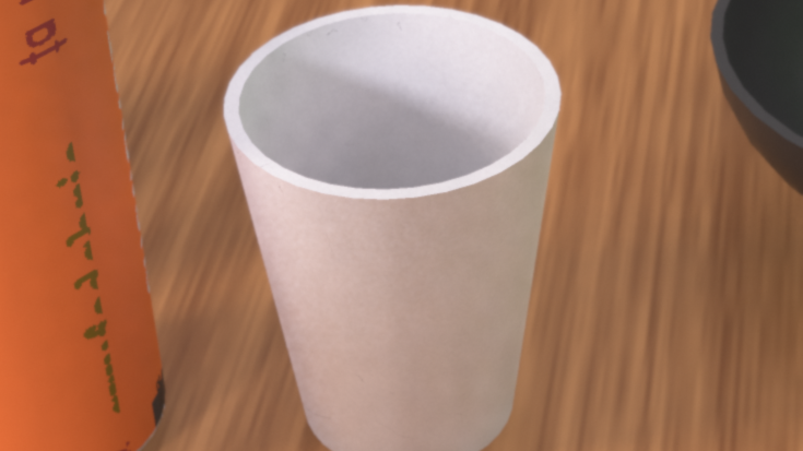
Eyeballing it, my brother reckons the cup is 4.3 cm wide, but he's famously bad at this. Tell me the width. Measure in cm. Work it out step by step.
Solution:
Distance ~ 41.0 cm
Edge pixels: (267, 273), (544, 198)
Span in the image = sqrt((544 - 267)**2 + (273 - 198)**2) = 287 px
Focal length ~ 2020 px
Actual span = distance * span in the image / focal length = 41.0 * 287 / 2020 = 5.8 cm
